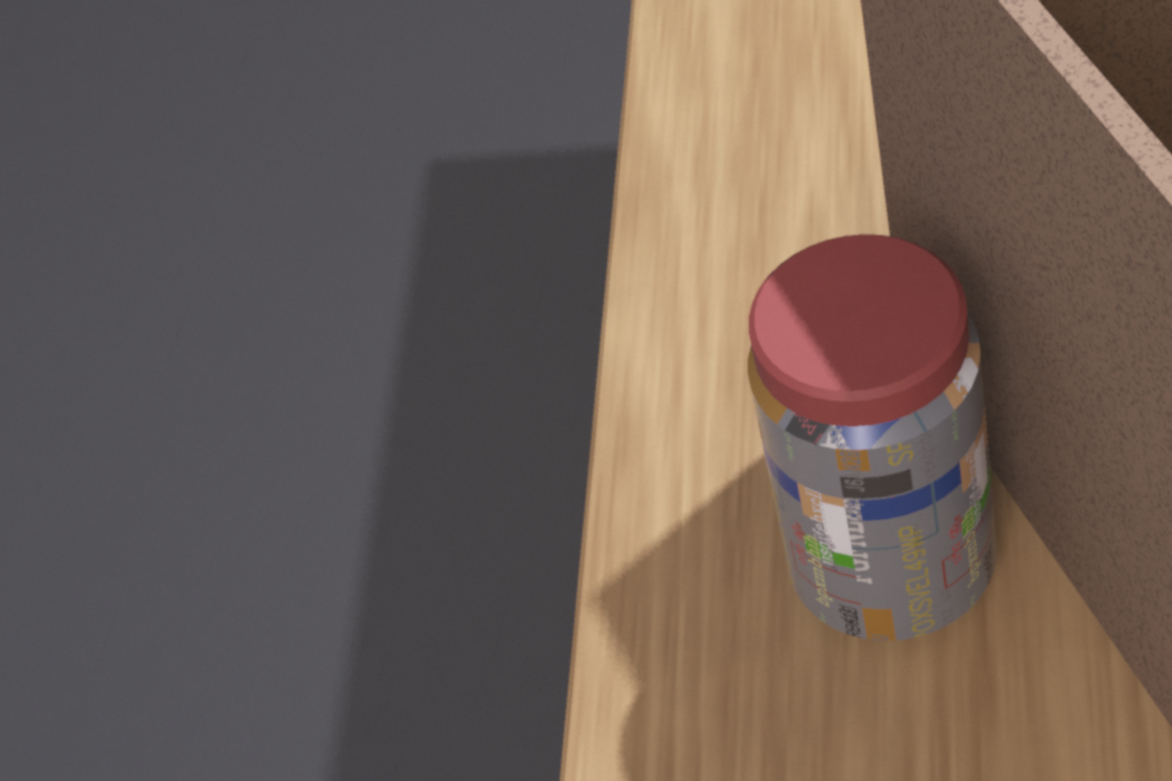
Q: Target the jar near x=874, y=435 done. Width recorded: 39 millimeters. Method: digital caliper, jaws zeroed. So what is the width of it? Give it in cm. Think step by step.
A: Actual size = 3.9 cm (from the question)
There's nothing to calculate: the width is 3.9 cm.
